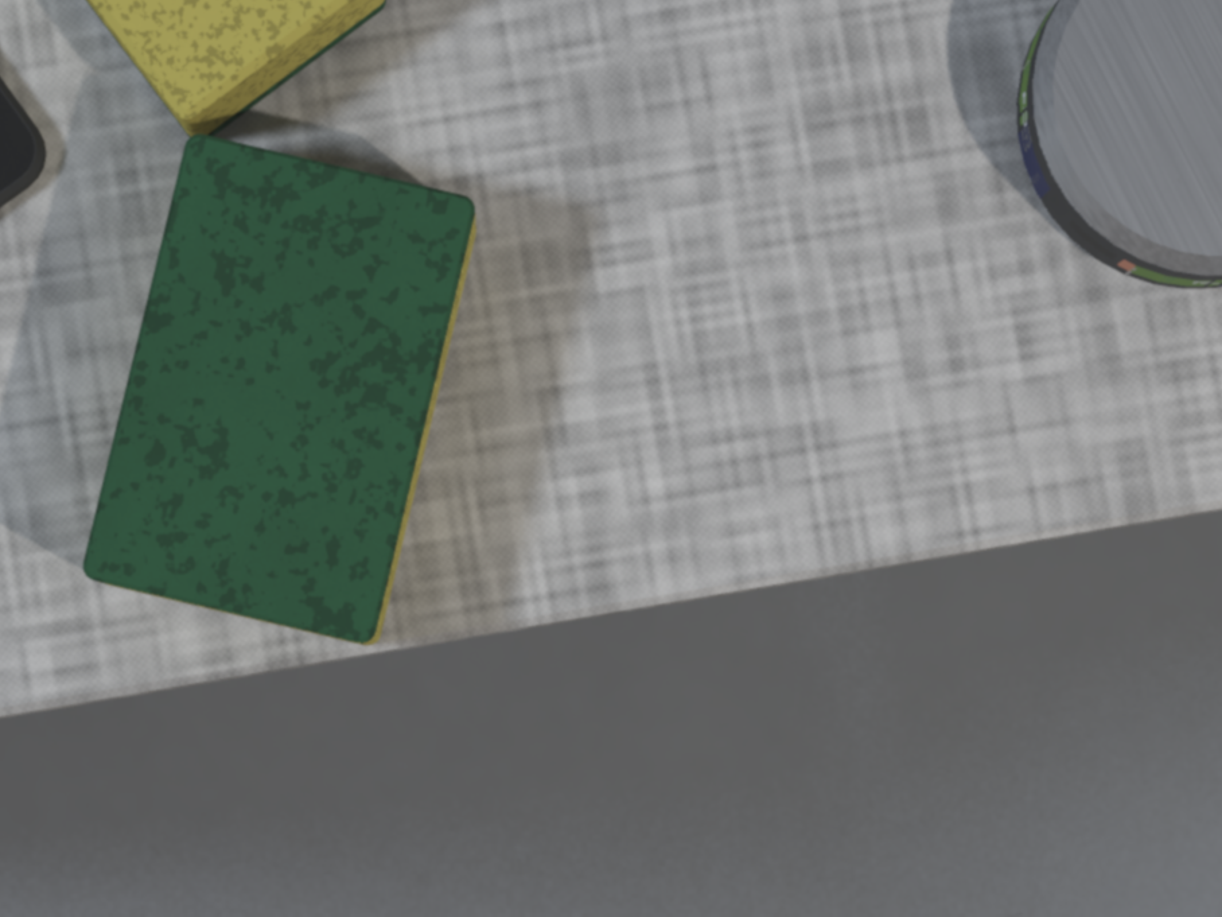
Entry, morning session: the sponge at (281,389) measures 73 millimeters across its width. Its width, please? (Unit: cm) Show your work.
True size ≈ 7.3 cm (as stated)
No estimate is needed, so the answer is 7.3 cm.
